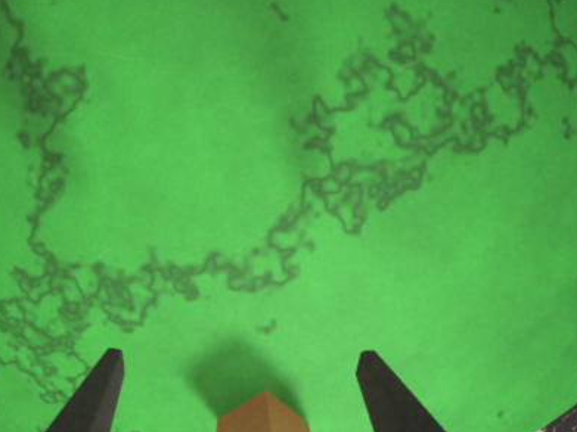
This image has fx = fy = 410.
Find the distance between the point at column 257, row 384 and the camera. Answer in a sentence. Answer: The distance from the camera to the point at column 257, row 384 is 23.1cm.
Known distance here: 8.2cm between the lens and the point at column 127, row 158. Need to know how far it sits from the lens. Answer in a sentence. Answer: The point at column 127, row 158 sits 8.2cm from the camera.
